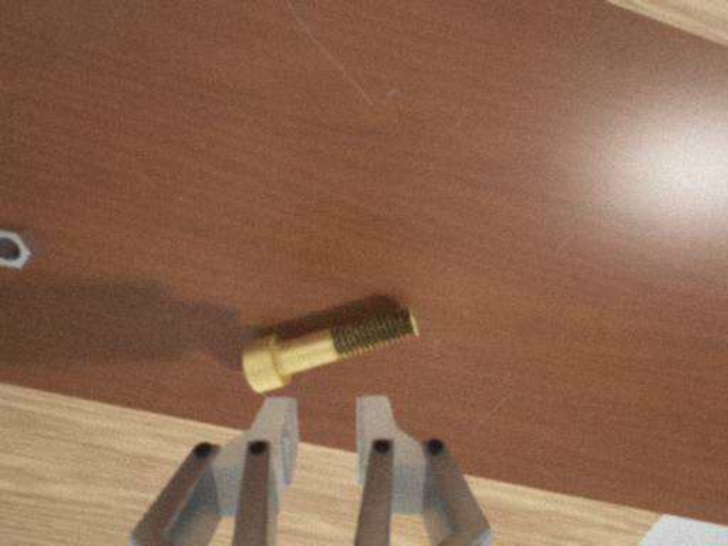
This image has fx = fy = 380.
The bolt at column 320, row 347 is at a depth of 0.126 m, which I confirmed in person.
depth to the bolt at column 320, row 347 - 0.126 m
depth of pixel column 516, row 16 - 0.105 m
